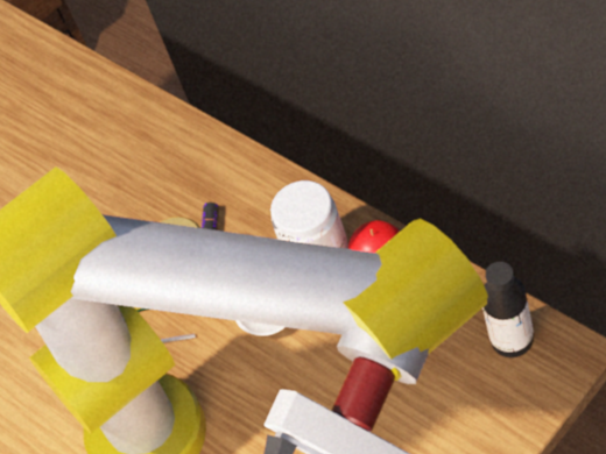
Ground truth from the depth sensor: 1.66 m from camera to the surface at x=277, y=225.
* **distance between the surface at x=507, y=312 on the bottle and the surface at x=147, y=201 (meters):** 0.47
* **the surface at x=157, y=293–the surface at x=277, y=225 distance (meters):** 0.35
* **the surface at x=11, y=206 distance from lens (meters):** 1.32
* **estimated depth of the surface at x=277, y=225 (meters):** 1.66
